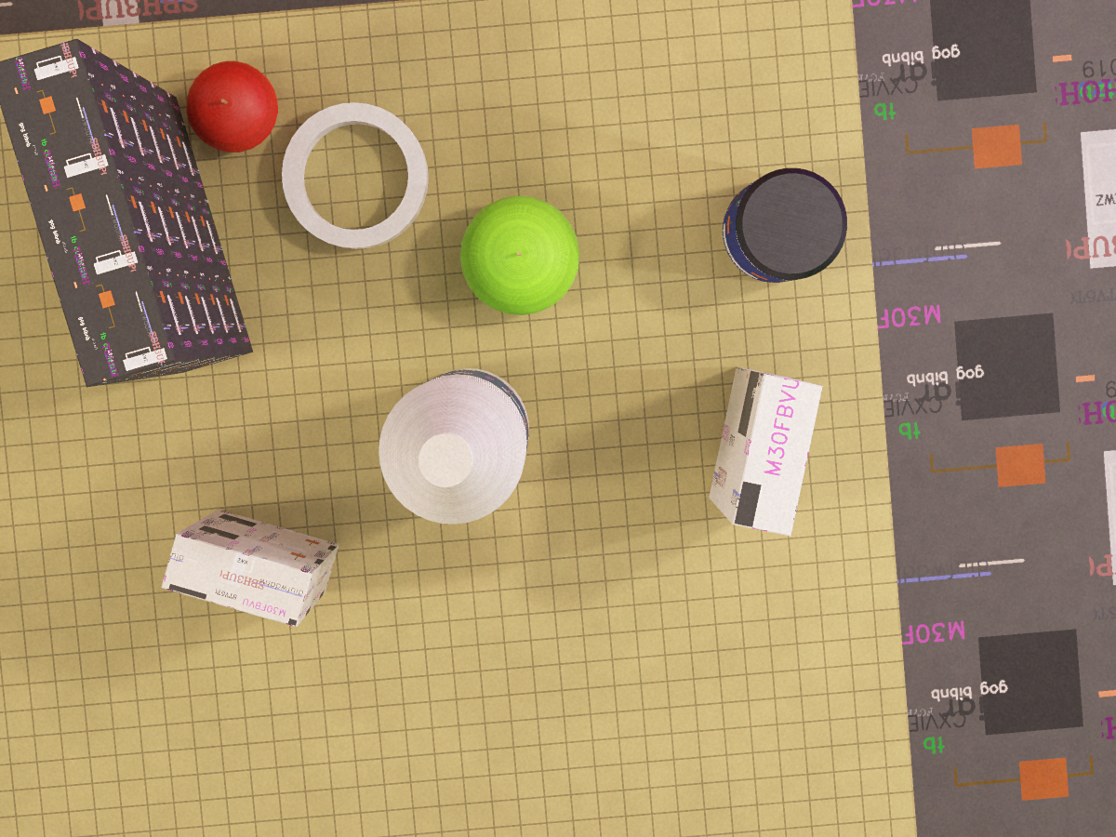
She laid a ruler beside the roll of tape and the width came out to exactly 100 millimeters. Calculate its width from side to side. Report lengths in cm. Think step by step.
Physical span ≈ 10.0 cm (from the question)
There's nothing to calculate: the width is 10.0 cm.
